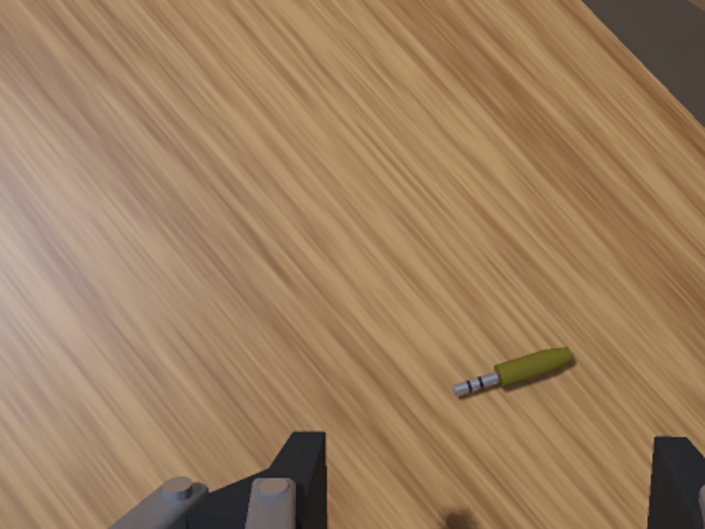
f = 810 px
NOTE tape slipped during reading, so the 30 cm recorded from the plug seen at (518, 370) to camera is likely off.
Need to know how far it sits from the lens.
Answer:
Approx. 23.5 cm.
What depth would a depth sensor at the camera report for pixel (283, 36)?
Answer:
Approx. 26.2 cm.
